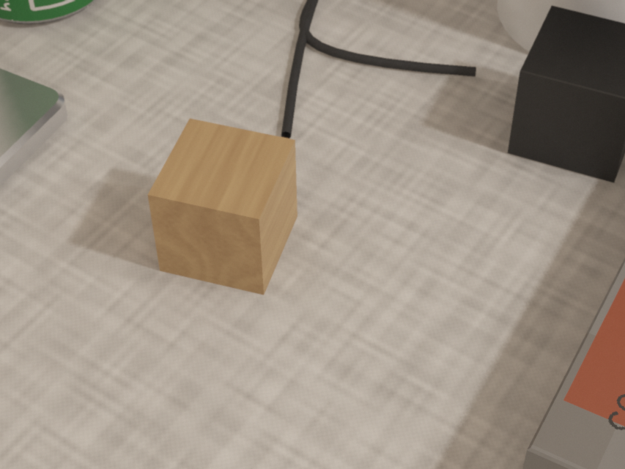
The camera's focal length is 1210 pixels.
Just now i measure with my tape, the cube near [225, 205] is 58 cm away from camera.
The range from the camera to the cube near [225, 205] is 58 cm.
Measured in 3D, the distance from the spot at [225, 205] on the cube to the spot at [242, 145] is 4 cm.
